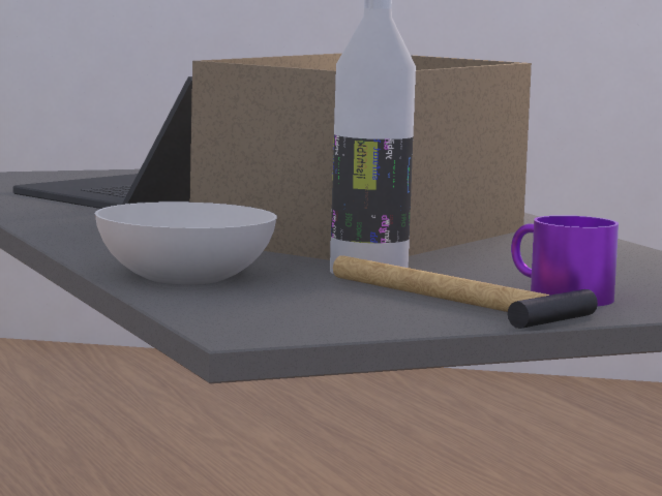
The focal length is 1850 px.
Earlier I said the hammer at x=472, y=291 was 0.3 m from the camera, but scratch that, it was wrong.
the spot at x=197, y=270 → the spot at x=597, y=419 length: 2.9 m
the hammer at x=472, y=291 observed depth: 1.9 m
